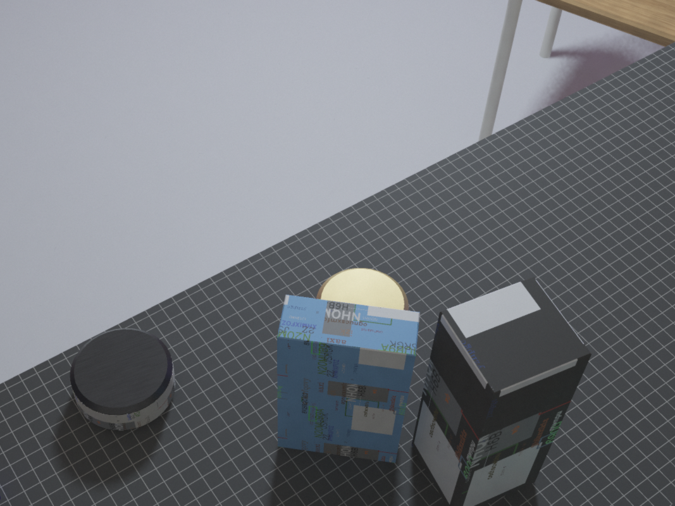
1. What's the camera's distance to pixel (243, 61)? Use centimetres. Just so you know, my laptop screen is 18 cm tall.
The camera sees pixel (243, 61) at a depth of 244.2 cm.
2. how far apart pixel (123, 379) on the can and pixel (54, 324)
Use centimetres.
The direct distance between pixel (123, 379) on the can and pixel (54, 324) works out to 117.7 cm.
